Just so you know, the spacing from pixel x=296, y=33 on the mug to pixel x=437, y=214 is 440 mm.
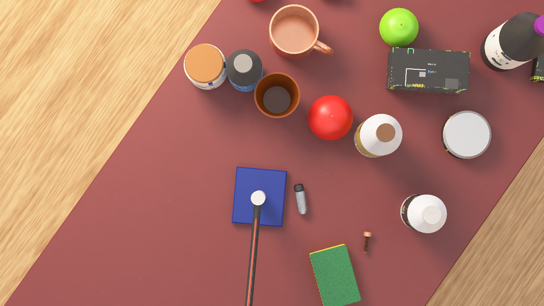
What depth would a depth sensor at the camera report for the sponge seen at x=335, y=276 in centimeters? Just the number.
185
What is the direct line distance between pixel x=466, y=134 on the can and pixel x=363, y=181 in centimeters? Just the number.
21
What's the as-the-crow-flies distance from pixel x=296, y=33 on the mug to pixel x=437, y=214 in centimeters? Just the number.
44
